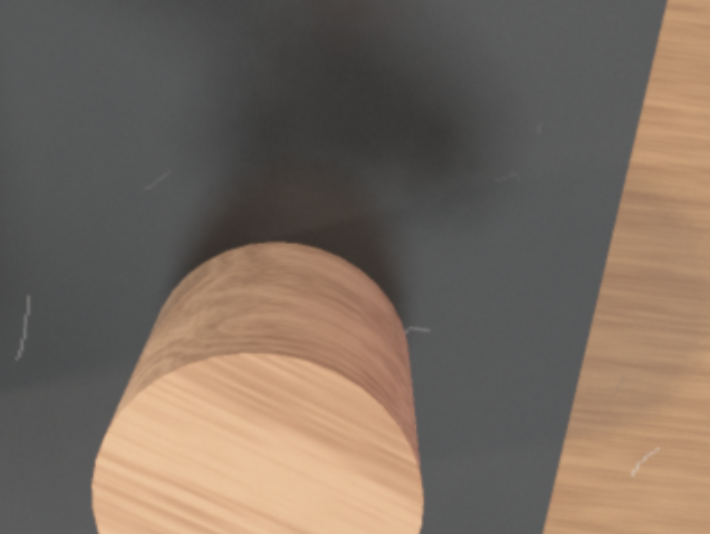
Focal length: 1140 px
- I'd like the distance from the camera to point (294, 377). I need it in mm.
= 182
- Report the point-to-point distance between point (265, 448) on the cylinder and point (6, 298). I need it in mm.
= 82
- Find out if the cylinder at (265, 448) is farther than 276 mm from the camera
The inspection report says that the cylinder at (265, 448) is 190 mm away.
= Nope.
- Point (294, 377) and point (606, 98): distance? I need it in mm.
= 91
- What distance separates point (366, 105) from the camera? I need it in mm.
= 230
